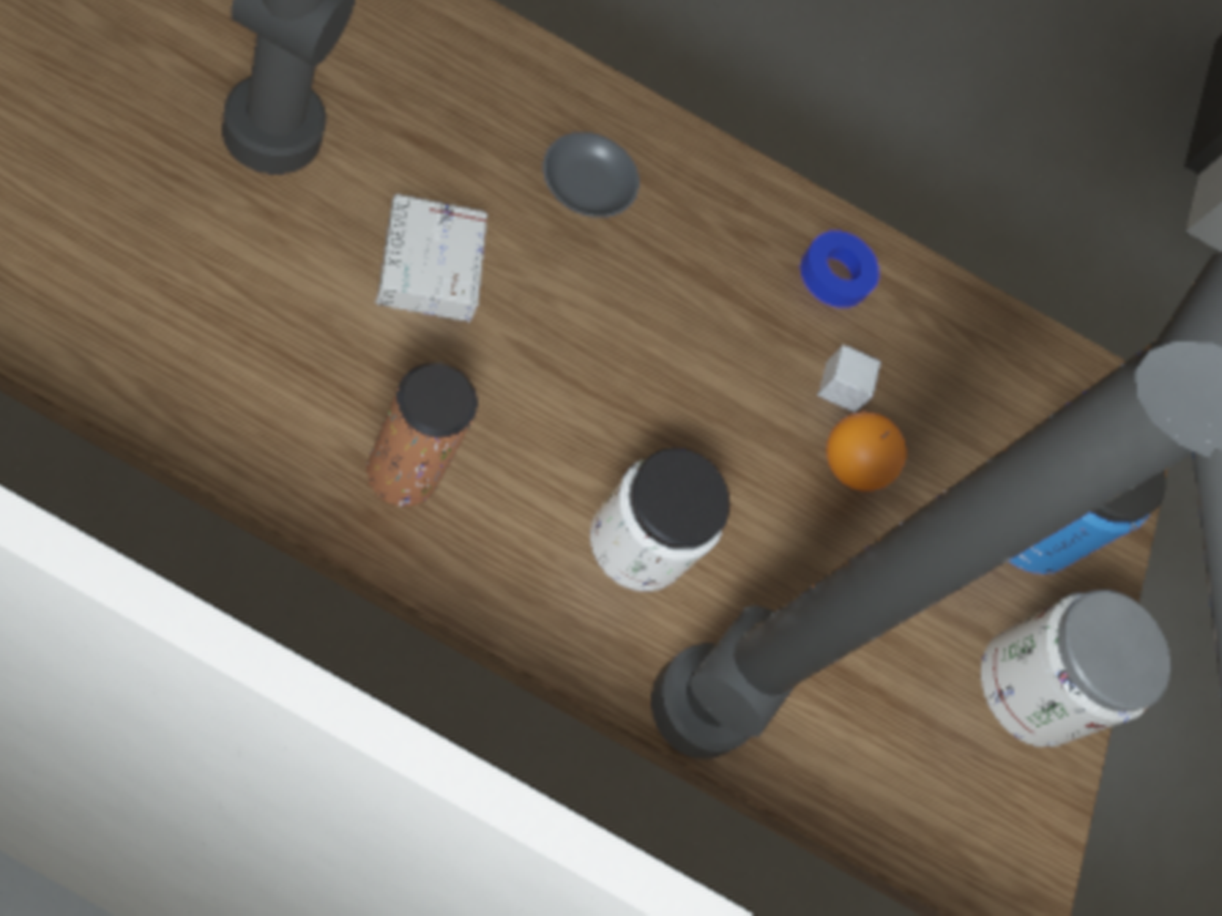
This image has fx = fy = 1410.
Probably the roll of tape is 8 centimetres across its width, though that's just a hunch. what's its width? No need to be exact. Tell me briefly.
The true width of the roll of tape is 6 centimetres.
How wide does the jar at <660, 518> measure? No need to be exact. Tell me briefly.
Measured across, the jar at <660, 518> comes to 7 centimetres.
